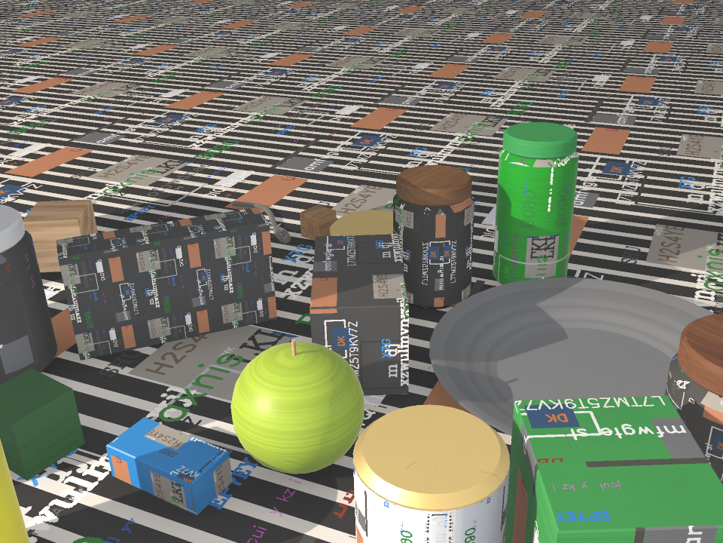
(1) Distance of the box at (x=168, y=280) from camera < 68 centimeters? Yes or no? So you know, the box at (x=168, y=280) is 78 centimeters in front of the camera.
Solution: no
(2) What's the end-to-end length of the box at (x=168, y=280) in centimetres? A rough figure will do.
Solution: 20 centimeters
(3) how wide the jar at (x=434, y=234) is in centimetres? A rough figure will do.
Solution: 8 centimeters
